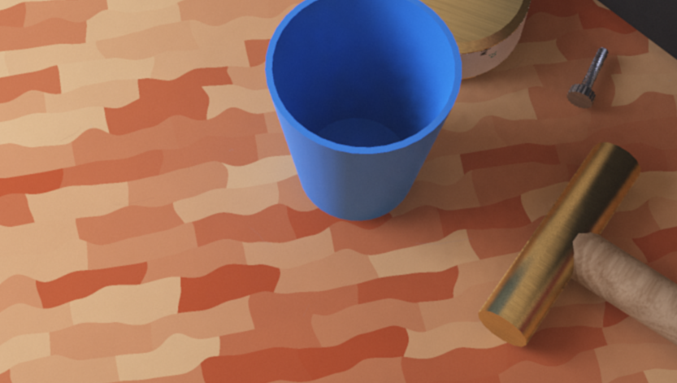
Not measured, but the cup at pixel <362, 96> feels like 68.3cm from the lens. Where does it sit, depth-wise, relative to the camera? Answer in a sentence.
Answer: The cup at pixel <362, 96> has a depth from the camera of 56.9cm.
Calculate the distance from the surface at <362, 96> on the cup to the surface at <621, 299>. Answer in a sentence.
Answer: The straight-line distance between the surface at <362, 96> on the cup and the surface at <621, 299> is 16.3cm.
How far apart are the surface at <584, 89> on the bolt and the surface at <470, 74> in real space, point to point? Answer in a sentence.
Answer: The surface at <584, 89> on the bolt and the surface at <470, 74> are 6cm apart.
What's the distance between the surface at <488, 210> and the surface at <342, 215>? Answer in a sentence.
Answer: A string stretched from the surface at <488, 210> to the surface at <342, 215> would measure 7.5cm.
